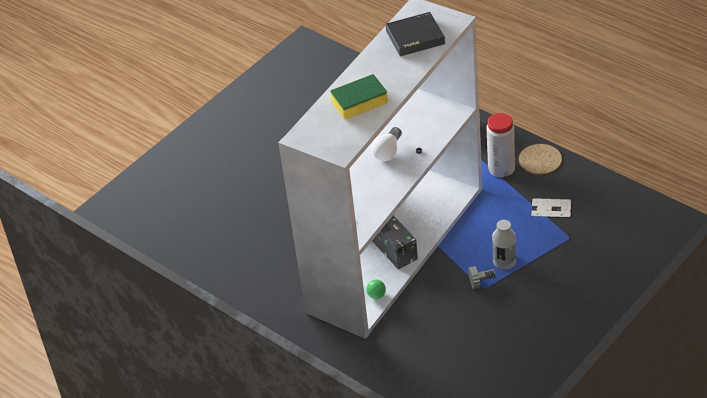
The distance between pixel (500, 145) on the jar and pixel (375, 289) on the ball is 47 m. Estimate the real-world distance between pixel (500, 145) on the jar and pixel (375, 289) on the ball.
That 47 m doesn't fit this picture. I'd estimate 47 centimeters.
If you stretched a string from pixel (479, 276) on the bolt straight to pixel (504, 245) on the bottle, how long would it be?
8 centimeters
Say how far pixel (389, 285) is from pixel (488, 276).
21 centimeters
